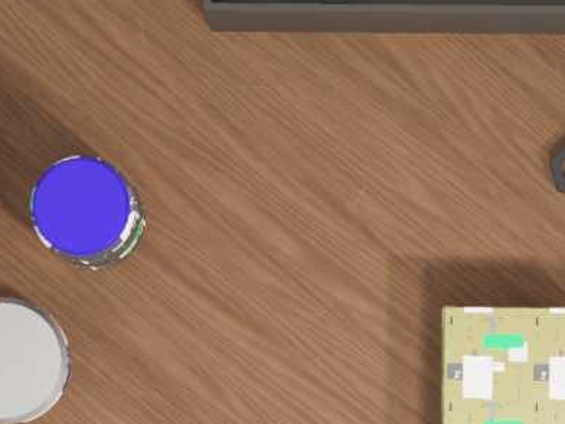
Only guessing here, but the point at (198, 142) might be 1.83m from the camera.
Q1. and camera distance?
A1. about 2.57m

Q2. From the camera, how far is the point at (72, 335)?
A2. about 2.56m

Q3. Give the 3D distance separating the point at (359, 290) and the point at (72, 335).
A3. about 0.2m

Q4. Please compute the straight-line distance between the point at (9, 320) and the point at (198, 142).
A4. about 0.18m

